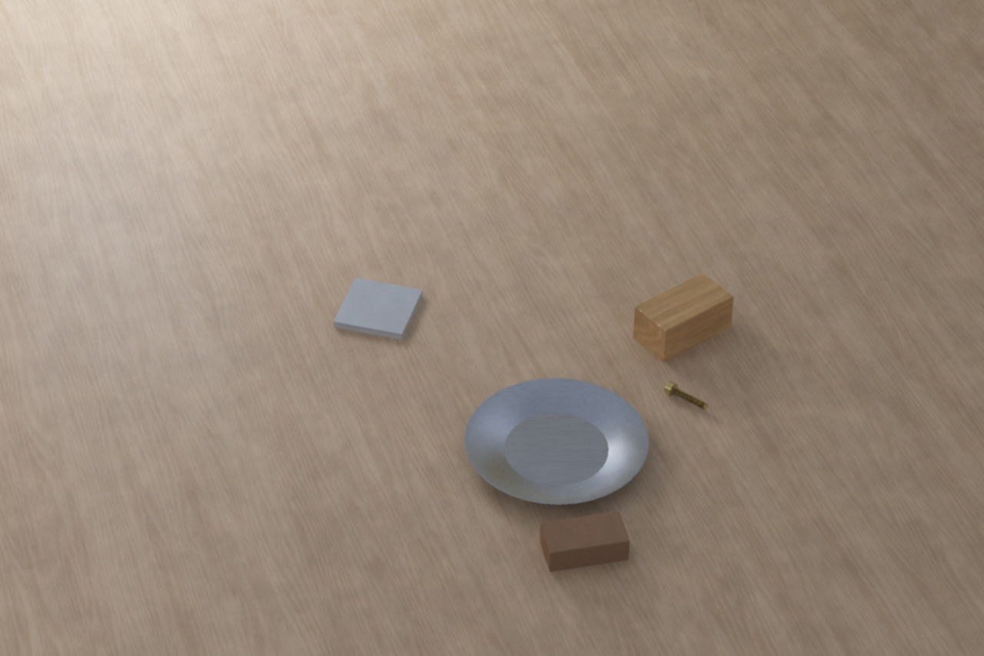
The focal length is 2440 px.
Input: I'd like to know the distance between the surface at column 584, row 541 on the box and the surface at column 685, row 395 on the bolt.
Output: That's roughly 0.27 metres.
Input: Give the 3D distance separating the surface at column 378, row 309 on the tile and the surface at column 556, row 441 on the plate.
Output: 0.29 metres or so.
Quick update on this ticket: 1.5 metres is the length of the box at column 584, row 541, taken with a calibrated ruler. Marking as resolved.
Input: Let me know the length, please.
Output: About 0.09 metres, going by the photo. Is 1.5 metres a typo?
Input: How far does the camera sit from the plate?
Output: 2.61 metres.
